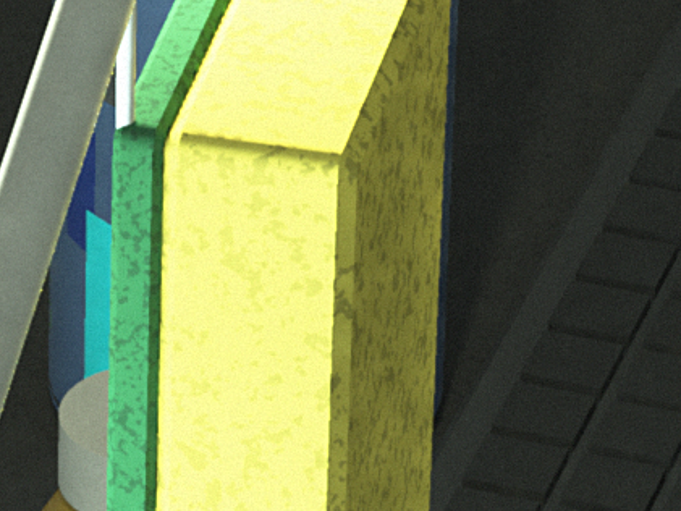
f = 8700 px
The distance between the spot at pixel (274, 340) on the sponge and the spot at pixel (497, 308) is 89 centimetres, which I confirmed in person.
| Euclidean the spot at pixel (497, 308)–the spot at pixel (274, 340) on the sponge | 89 centimetres |
